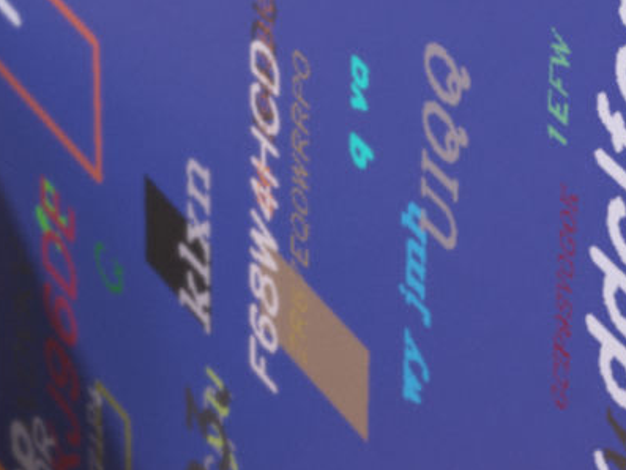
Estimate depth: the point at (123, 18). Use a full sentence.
Along the camera's viewing axis, the point at (123, 18) is 47.2 cm out.
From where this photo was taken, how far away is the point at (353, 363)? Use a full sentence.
Along the camera's viewing axis, the point at (353, 363) is 43.9 cm out.
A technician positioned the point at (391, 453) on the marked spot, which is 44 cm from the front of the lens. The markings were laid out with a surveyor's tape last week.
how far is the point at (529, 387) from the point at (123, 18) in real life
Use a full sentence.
A straight line from the point at (123, 18) to the point at (529, 387) would be 8.7 cm long.
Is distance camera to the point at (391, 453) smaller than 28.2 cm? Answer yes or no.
No
